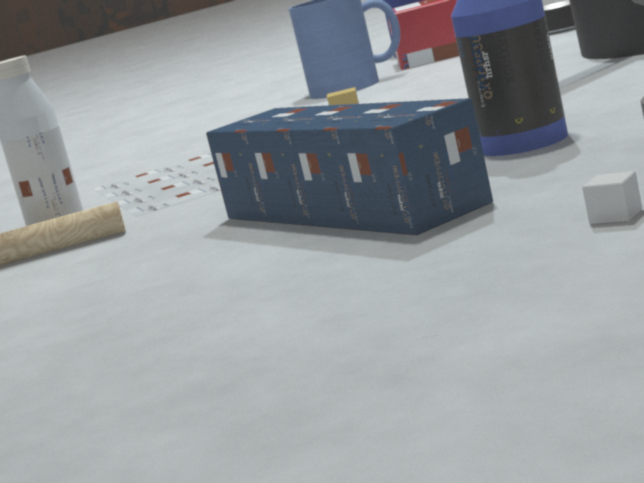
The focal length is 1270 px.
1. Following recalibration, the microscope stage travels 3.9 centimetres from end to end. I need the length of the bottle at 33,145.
13.4 centimetres
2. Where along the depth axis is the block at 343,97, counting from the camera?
135.2 centimetres
